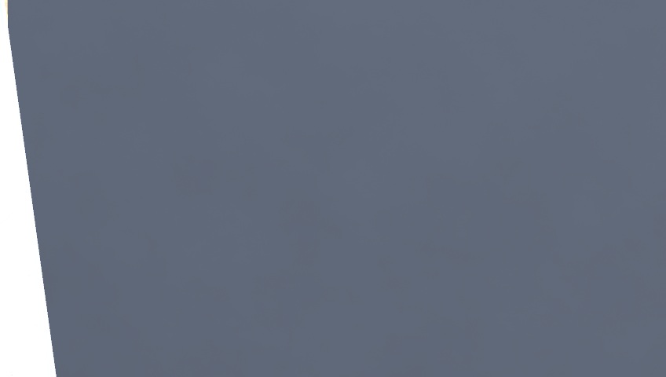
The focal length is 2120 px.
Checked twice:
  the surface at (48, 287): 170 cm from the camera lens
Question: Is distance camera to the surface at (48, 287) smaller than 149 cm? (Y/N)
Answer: N

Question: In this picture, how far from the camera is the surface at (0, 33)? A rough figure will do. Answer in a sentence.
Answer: It's 92 cm away.

